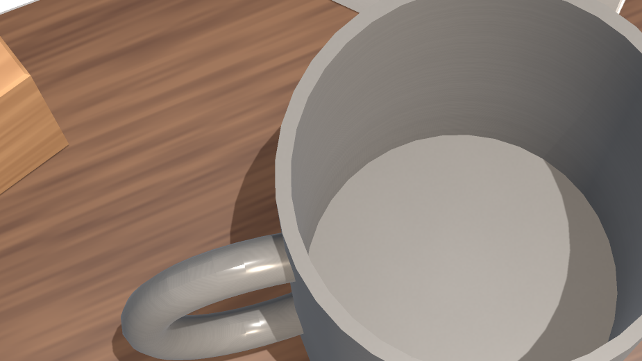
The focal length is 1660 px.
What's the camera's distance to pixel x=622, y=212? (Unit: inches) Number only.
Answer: 15
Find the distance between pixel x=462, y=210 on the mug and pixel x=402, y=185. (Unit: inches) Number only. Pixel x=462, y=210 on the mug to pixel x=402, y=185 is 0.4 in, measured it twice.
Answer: 0.4
